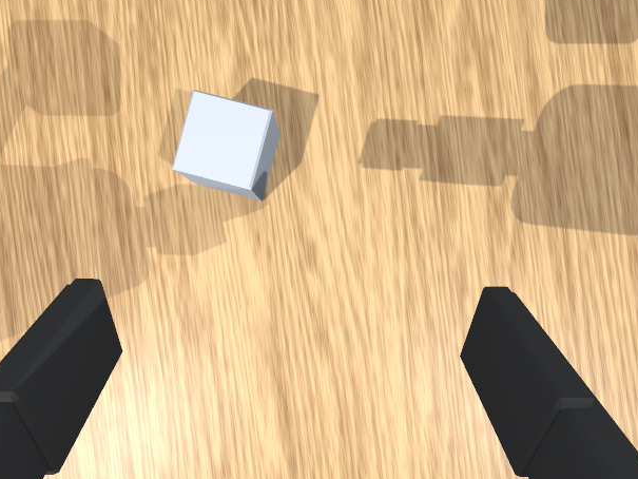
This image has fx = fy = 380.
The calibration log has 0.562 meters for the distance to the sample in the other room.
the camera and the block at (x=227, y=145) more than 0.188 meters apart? No.
